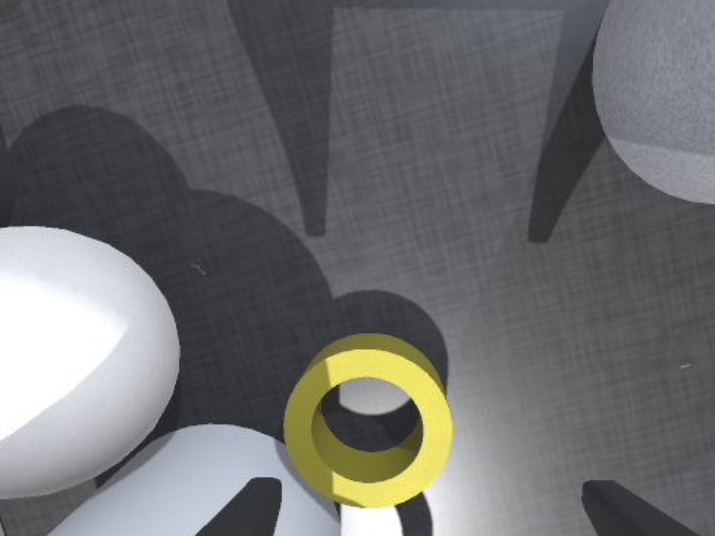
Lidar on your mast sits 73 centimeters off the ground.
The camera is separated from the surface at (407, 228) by 15 centimeters.
